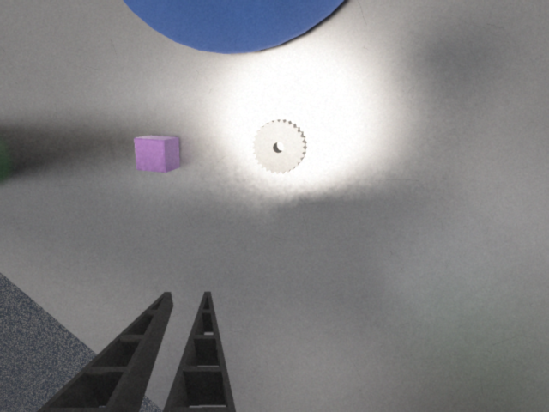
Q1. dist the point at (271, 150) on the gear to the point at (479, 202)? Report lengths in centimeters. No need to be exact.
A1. 19 cm

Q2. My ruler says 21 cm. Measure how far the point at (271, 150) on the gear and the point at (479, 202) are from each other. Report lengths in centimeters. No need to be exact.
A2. 21 cm

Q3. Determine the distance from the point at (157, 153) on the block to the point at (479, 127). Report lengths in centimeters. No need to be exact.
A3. 31 cm

